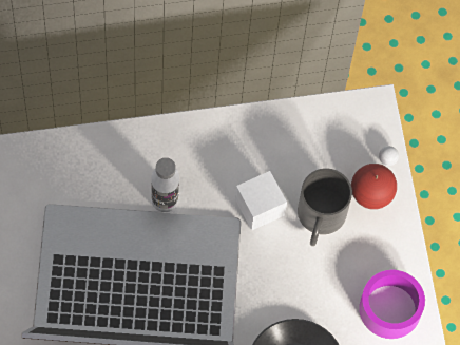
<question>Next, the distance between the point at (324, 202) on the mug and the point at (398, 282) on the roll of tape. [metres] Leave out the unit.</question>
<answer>0.18</answer>
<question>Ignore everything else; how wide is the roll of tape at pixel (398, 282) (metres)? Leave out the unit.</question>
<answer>0.09</answer>
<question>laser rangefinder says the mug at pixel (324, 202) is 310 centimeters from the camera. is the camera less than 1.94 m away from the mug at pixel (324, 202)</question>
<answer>No.</answer>
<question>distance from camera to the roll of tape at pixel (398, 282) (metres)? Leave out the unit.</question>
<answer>3.03</answer>
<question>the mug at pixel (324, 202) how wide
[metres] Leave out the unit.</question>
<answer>0.07</answer>
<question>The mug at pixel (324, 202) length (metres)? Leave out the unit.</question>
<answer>0.12</answer>
